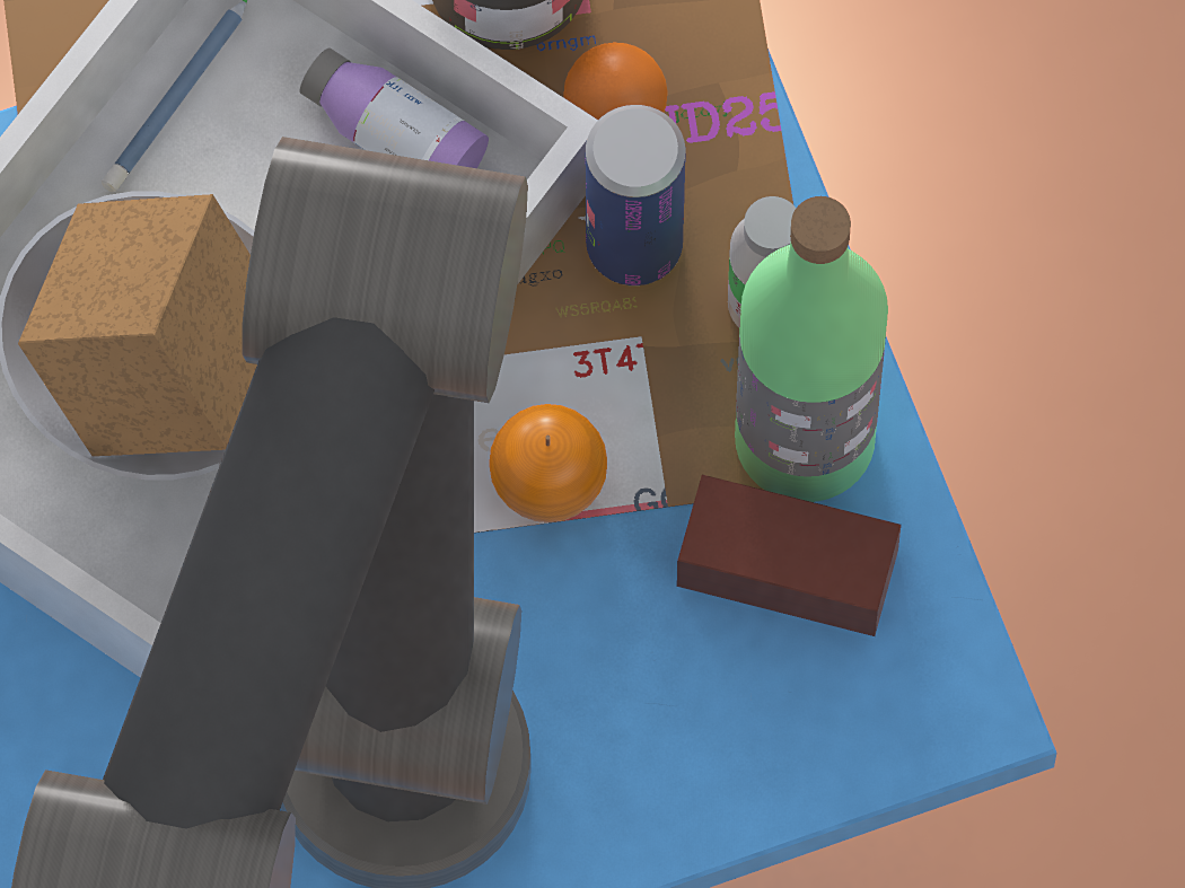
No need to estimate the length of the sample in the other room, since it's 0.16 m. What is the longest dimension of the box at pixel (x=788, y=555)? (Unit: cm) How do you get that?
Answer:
Depth ~ 377.5 cm
Opposite edges: (686, 529), (889, 580)
Span in the image = sqrt((889 - 686)**2 + (580 - 529)**2) = 209 px
Focal length ~ 7100 px
True span = depth * span in the image / focal length = 377.5 * 209 / 7100 = 11.1 cm
